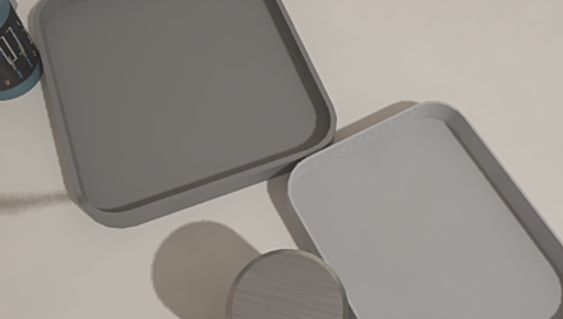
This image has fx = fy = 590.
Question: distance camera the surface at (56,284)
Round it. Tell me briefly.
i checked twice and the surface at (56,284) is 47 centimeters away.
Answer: According to the information above, 47 centimeters.

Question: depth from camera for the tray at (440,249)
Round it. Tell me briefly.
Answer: The depth is 48 centimeters.

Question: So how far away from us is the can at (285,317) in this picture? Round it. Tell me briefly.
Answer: It's 35 centimeters away.

